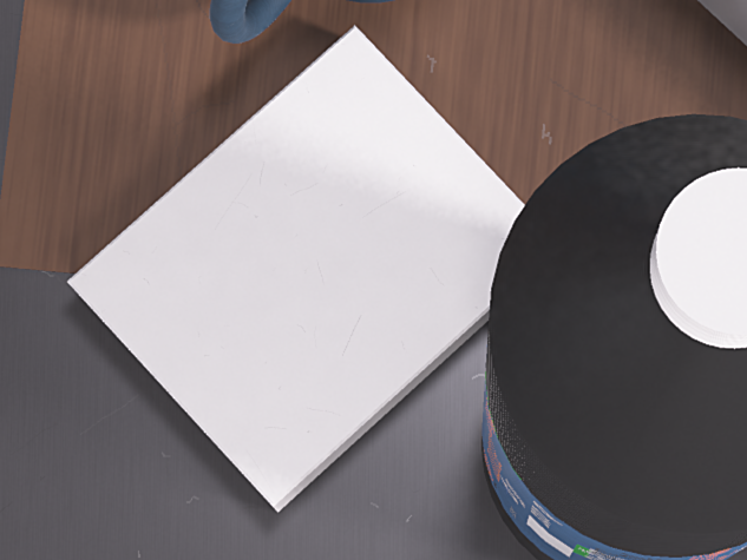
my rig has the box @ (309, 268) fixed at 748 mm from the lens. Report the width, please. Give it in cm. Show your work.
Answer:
Depth ≈ 74.8 cm (your figure)
Edge pixels: (172, 396), (458, 136)
Apparent span = √((458 - 172)² + (396 - 136)²) = 387 px
Focal length ≈ 2560 px
True span = depth · apparent span / focal length = 74.8 · 387 / 2560 = 11.3 cm
